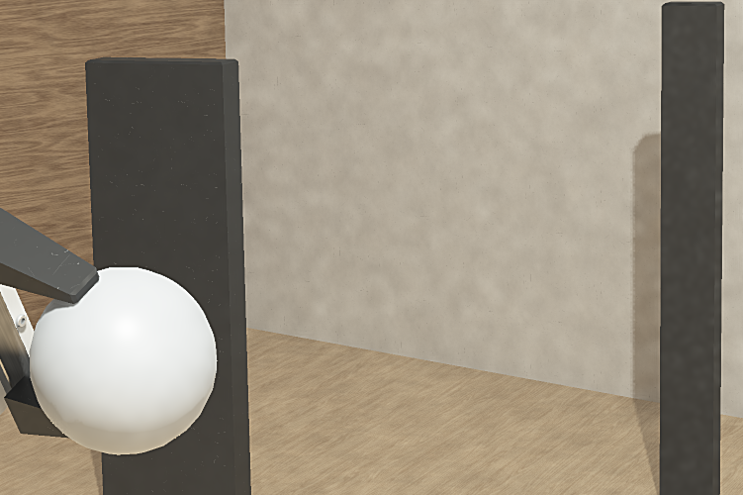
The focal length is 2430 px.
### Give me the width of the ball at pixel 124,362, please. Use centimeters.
6.6

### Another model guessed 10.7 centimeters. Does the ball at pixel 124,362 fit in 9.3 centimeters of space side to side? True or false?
True.

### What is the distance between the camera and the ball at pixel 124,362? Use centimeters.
83.2

